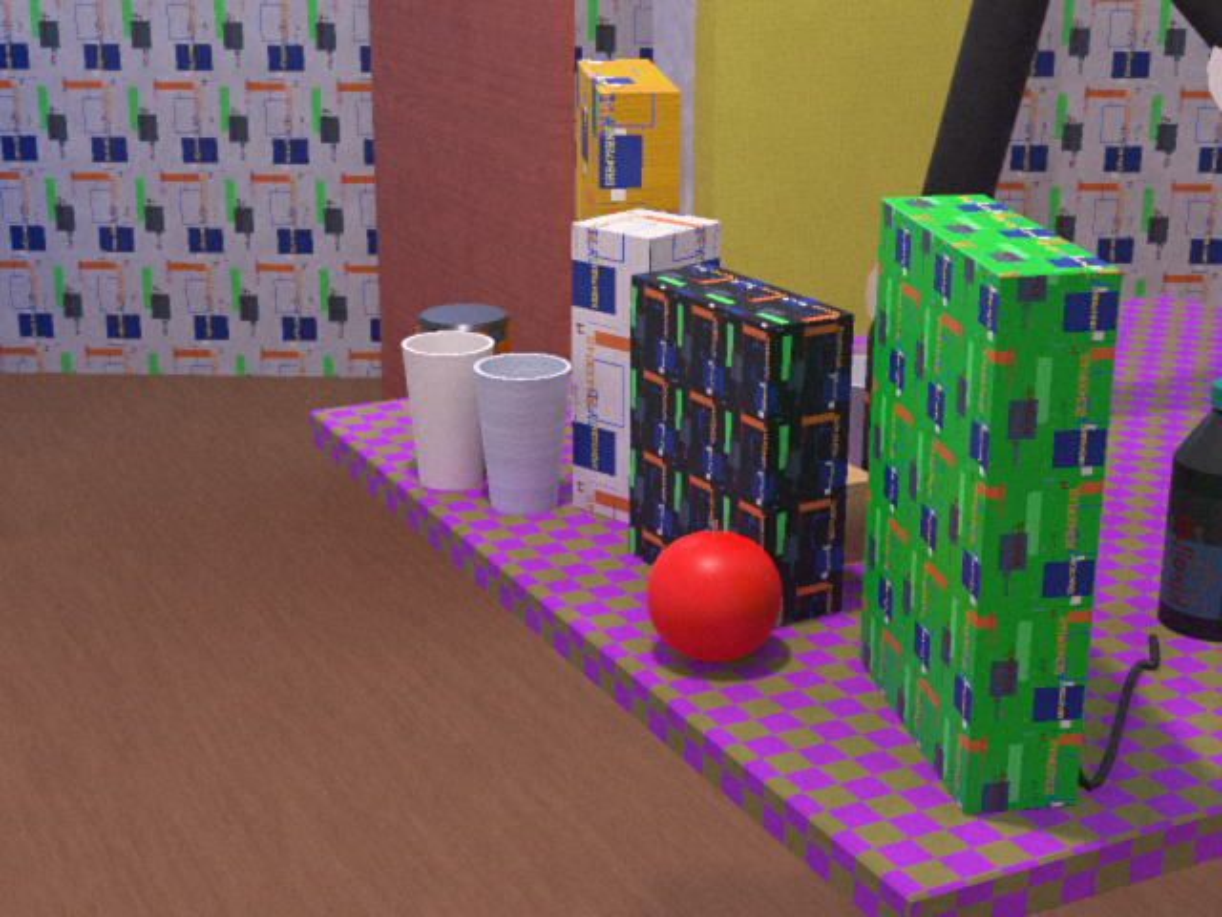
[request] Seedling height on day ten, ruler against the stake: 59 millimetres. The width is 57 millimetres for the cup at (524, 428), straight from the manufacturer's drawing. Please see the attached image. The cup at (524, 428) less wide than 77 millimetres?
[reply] Yes.
